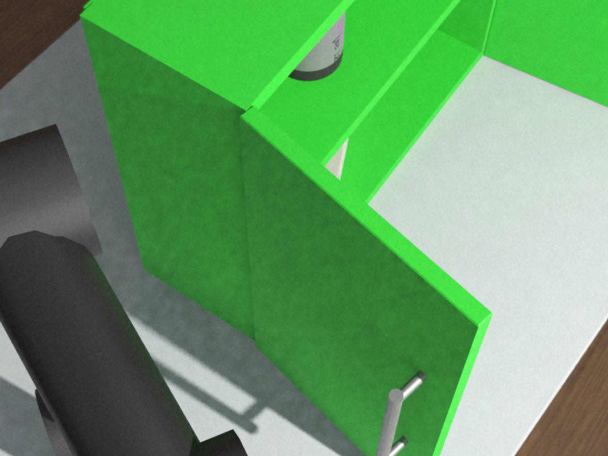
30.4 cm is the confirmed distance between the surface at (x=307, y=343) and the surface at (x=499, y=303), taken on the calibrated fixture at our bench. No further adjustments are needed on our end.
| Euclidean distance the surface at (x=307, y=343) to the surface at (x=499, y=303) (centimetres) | 30.4 |
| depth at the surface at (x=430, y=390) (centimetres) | 92 |
